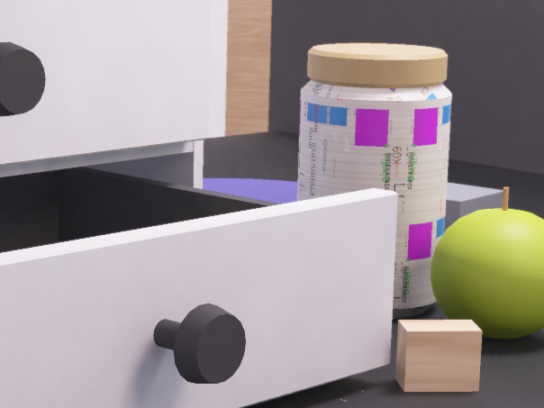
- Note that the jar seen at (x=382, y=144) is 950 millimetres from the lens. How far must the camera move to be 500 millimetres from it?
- 450 millimetres
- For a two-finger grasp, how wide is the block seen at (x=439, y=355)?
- Approximately 42 millimetres
